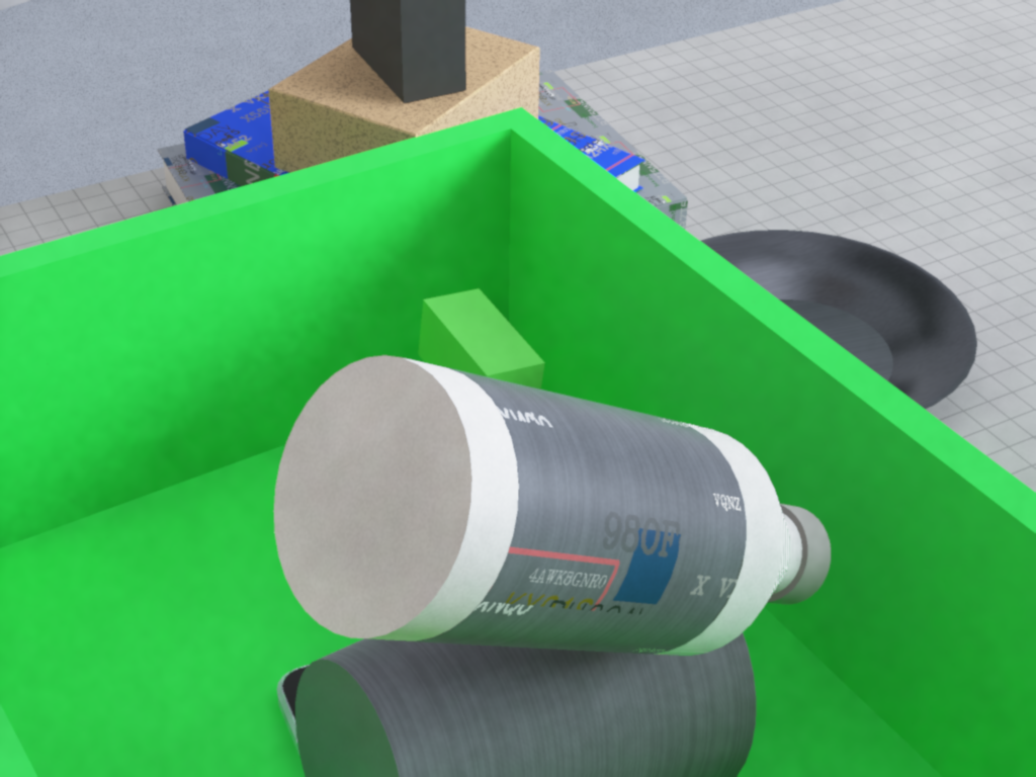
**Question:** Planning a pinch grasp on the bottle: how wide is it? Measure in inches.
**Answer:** 2.4

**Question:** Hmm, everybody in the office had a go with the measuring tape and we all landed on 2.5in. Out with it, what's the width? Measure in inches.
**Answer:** 2.5

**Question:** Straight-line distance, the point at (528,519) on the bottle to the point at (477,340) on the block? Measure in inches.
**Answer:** 9.4

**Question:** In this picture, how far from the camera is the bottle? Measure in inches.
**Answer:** 15

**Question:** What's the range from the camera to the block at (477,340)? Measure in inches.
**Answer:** 24.2

